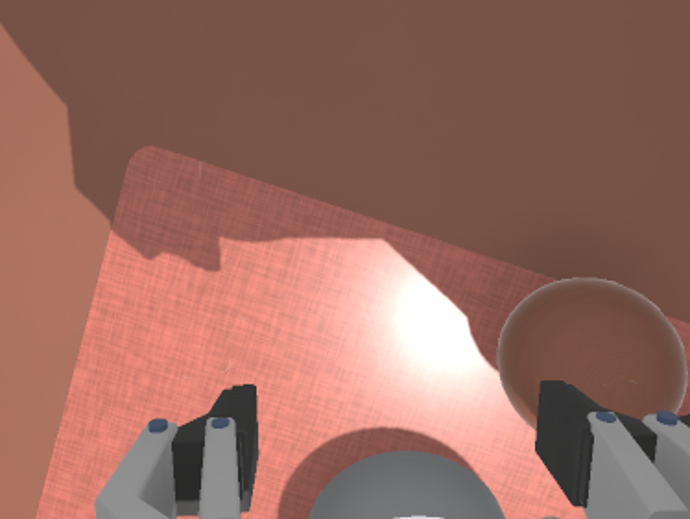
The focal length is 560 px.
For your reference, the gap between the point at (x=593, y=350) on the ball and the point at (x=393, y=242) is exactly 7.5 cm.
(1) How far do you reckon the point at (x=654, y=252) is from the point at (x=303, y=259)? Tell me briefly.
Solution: I get 12.6 cm.
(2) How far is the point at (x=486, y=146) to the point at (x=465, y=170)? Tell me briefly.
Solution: Straight line: 1.1 cm.
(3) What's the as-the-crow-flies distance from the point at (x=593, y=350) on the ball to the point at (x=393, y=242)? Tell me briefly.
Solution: I get 7.5 cm.
